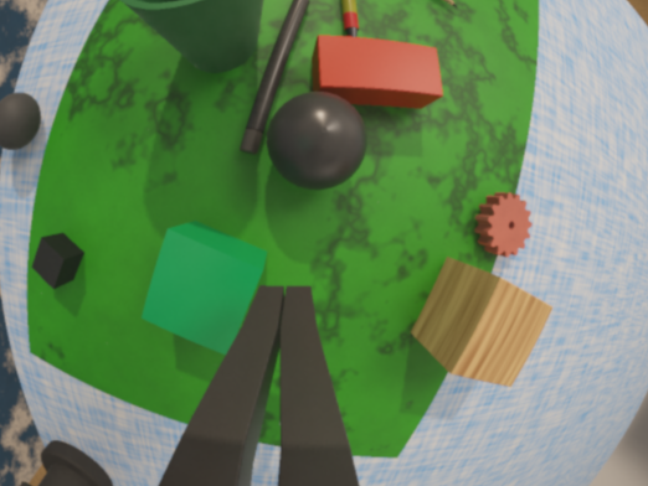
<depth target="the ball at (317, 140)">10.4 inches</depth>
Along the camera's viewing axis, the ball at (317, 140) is 10.4 inches out.
